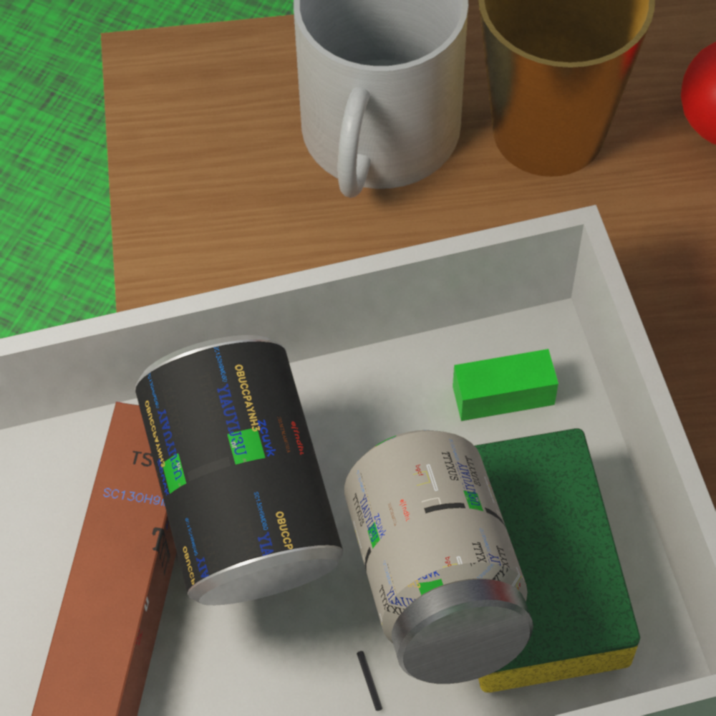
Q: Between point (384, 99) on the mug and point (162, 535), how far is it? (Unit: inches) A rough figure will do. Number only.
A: 10
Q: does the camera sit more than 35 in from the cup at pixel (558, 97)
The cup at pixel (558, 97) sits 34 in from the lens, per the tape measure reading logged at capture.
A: no
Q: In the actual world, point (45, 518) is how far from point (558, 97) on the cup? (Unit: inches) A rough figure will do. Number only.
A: 12
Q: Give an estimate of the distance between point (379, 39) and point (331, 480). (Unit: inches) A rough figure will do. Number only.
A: 10
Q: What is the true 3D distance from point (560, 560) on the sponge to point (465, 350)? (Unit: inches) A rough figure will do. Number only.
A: 5
